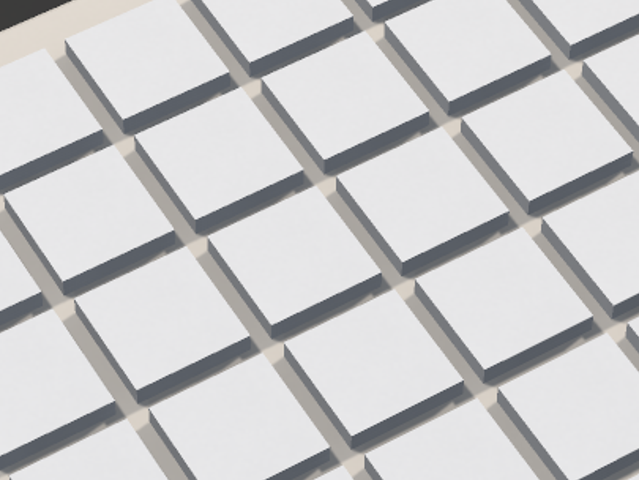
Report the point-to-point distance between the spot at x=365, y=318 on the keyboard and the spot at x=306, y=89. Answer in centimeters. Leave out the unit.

3.7

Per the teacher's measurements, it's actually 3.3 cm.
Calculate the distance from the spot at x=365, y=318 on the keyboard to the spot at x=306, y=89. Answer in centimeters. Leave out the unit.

3.3

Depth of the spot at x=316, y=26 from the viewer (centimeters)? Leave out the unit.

36.1

